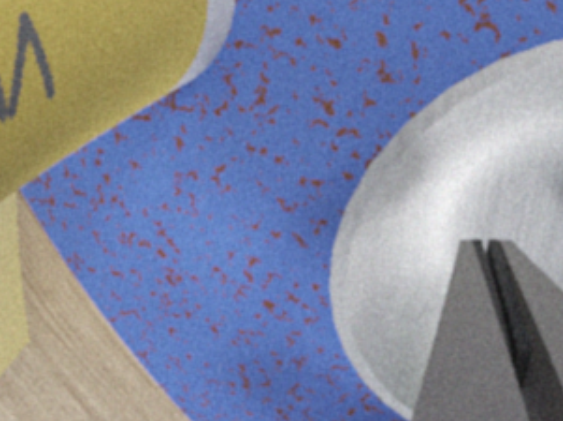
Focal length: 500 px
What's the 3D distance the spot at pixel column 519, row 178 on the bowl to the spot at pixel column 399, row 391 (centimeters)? In the real scene, the spot at pixel column 519, row 178 on the bowl and the spot at pixel column 399, row 391 are separated by 5.8 cm, point to point.
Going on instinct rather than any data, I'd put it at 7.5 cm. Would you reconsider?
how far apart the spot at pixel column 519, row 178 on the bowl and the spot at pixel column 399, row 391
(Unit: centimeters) Taking depth into account, the spot at pixel column 519, row 178 on the bowl and the spot at pixel column 399, row 391 are 5.8 cm apart.
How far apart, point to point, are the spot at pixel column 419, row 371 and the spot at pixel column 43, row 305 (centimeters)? In the real scene, the spot at pixel column 419, row 371 and the spot at pixel column 43, row 305 are separated by 14.7 cm, point to point.
